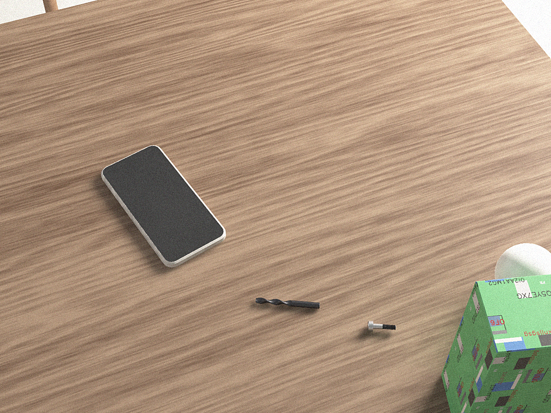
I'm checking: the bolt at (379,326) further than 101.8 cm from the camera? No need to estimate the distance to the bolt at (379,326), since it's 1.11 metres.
yes

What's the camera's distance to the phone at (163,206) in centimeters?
121.4

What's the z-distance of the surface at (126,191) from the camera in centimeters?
122.8

